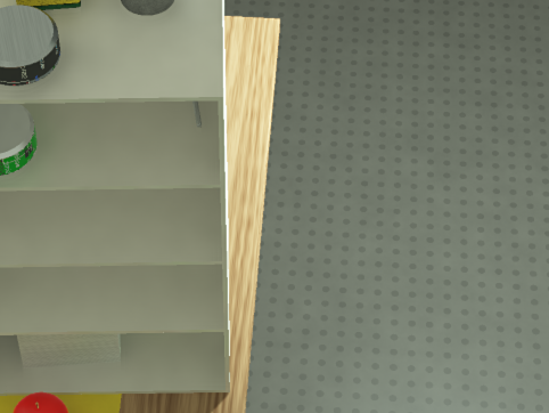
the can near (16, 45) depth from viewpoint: 152 cm.
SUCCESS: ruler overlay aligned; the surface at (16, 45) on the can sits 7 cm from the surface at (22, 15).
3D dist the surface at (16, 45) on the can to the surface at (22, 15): 7 cm.
